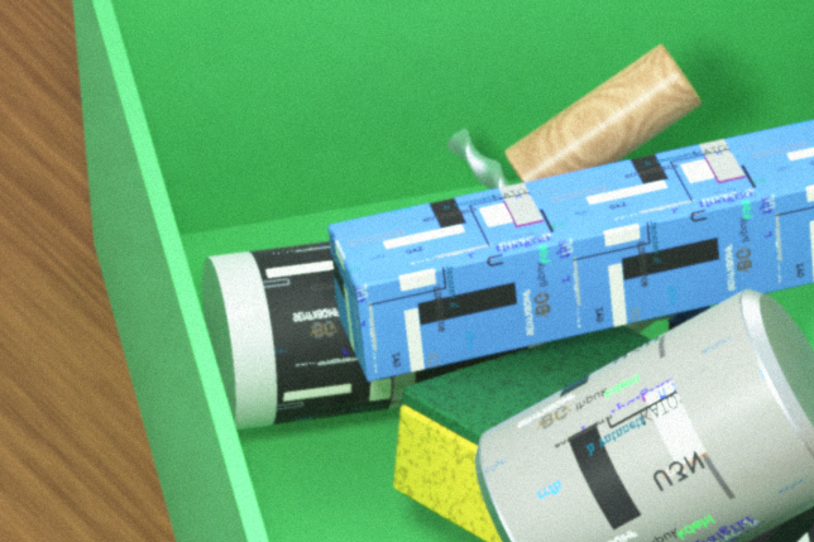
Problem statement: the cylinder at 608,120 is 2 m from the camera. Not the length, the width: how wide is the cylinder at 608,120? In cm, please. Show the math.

Distance from the camera ≈ 200.0 cm (your figure)
Endpoints: (582, 97), (623, 156)
Size in the image = √((623 - 582)² + (156 - 97)²) = 72 px
Focal length ≈ 6170 px
Physical size = distance from the camera × size in the image / focal length = 200.0 × 72 / 6170 = 2.3 cm
